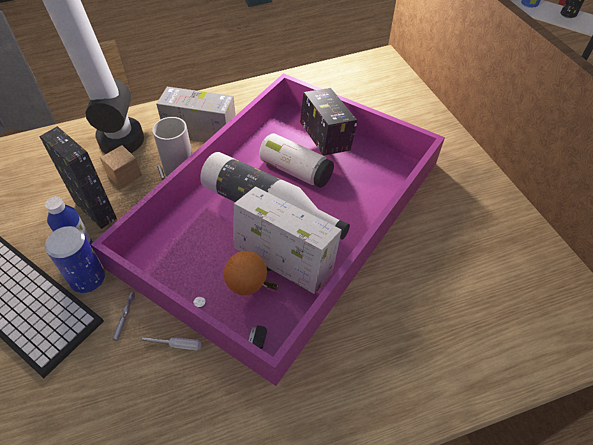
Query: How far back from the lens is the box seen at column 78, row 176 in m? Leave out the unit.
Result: 0.869
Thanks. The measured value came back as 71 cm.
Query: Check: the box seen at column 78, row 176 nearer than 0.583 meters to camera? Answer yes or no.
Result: No
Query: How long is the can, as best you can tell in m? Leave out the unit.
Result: 0.105
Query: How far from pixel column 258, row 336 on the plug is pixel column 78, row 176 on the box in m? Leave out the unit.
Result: 0.345
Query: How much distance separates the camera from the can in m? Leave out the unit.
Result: 0.668
